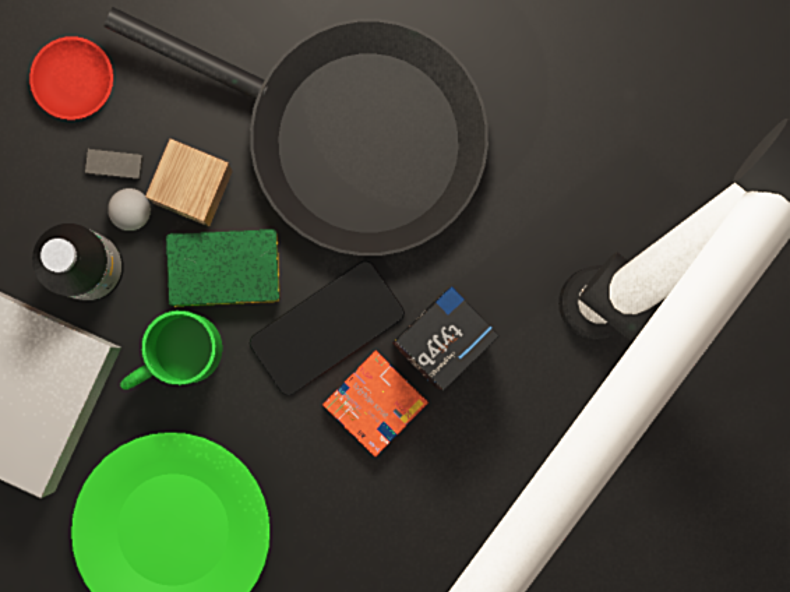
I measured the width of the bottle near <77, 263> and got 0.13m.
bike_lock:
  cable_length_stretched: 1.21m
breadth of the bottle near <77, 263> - 0.13m
